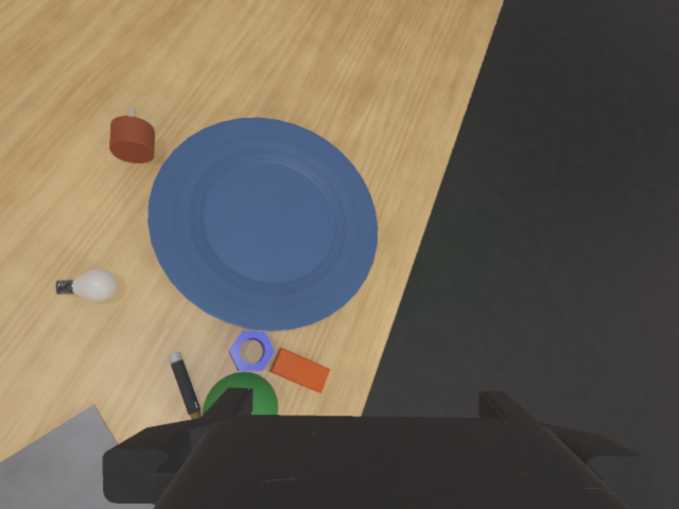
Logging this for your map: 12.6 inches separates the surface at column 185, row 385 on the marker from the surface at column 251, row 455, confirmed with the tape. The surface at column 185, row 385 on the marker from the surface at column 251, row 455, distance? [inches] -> 12.6 inches.
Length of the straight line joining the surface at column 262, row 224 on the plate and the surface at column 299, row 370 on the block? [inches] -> ~6.6 inches.
